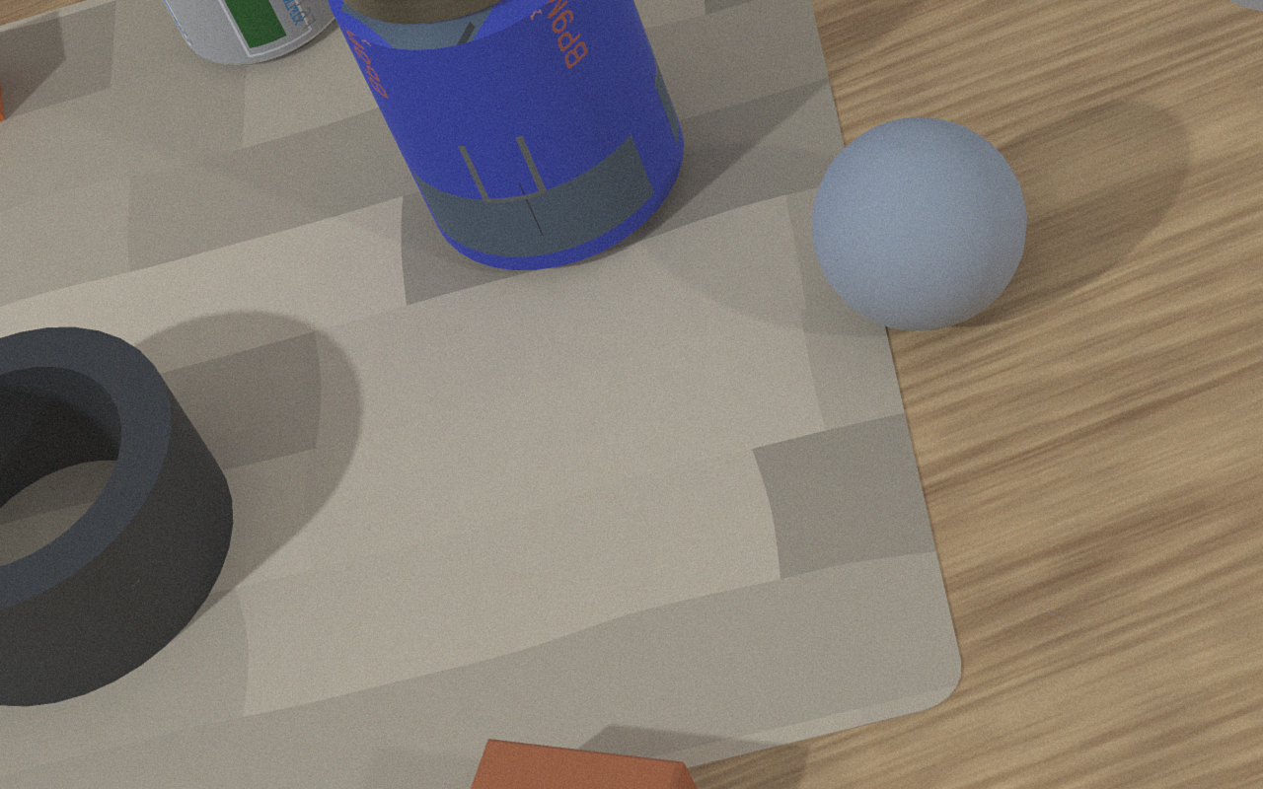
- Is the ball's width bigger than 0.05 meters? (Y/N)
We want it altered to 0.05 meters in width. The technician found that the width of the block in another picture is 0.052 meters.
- Y
